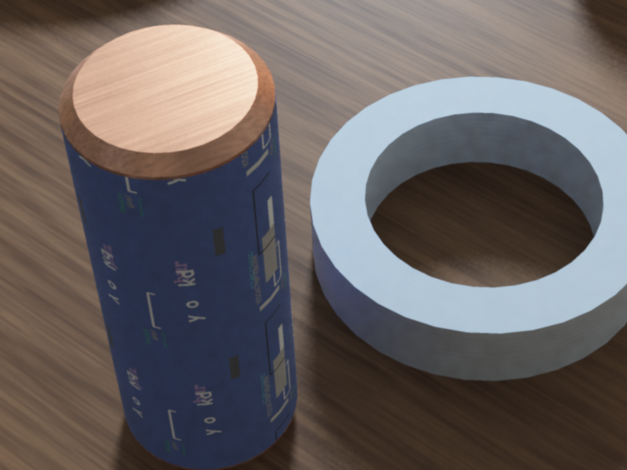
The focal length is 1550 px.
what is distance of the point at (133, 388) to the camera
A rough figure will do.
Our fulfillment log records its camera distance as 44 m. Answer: It looks closer to 44 cm, so I'd double-check that 44 m.
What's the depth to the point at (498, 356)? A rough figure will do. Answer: It's 47 cm away.
